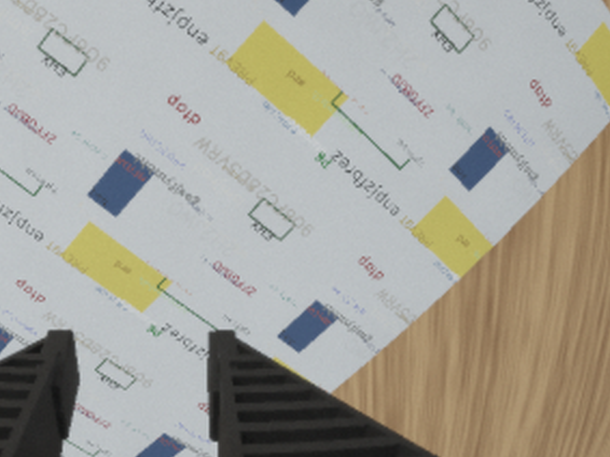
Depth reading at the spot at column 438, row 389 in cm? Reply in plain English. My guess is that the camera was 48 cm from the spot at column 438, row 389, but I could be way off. The spot at column 438, row 389 sits 24.7 cm from the camera.
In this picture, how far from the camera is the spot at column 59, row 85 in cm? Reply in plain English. The z-distance from the camera to the spot at column 59, row 85 is 16.9 cm.
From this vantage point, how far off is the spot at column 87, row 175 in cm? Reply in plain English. The spot at column 87, row 175 sits 18.3 cm from the camera.
